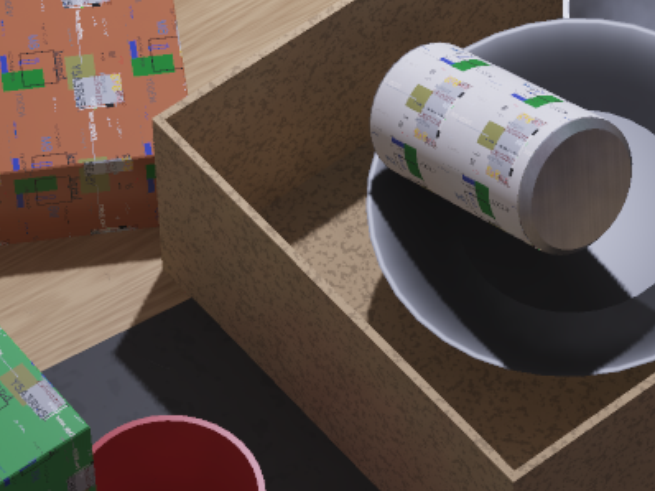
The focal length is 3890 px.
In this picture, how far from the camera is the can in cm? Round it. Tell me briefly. Seen from the camera, the can lies at a depth of 176 centimetres.
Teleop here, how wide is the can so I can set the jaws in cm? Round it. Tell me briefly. The can has a width of 6 centimetres.
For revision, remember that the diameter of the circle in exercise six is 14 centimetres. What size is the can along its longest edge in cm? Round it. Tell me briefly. The overall length of the can works out to 13 centimetres.
